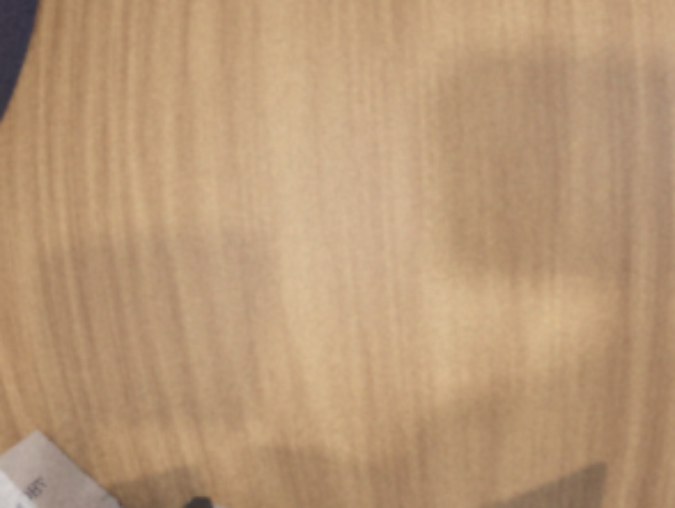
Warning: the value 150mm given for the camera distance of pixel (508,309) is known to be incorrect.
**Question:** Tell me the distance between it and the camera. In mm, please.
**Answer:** 100mm

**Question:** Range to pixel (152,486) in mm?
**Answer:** 127mm

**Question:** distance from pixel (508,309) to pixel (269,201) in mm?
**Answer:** 57mm

